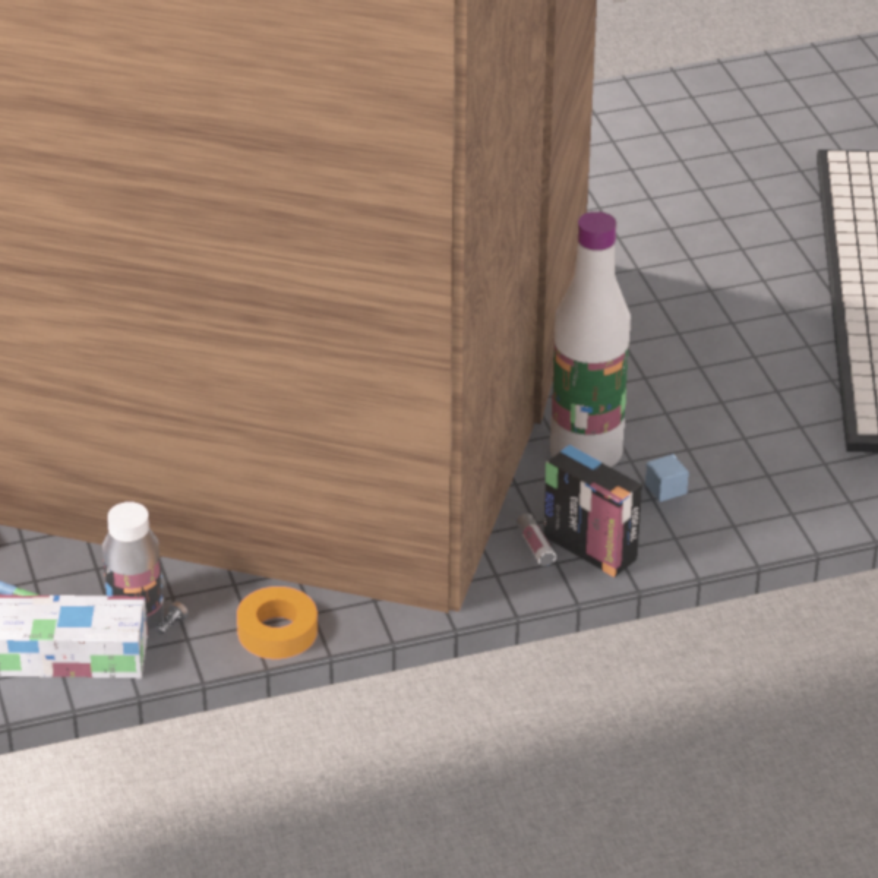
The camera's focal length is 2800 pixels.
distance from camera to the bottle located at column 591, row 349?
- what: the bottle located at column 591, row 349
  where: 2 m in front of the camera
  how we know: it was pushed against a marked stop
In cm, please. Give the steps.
Depth ≈ 200.0 cm (your figure)
So the depth is 200.0 cm.
